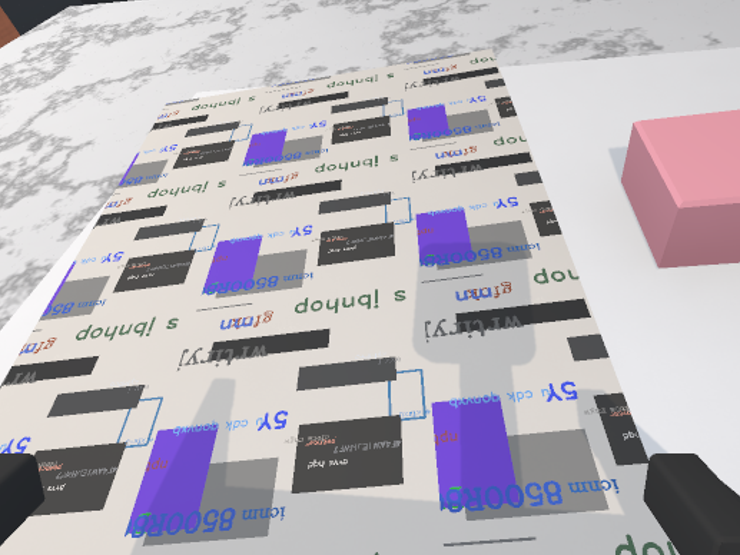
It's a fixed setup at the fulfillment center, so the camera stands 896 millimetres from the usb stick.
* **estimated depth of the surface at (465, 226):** 196 millimetres
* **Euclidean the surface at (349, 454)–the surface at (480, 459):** 37 millimetres
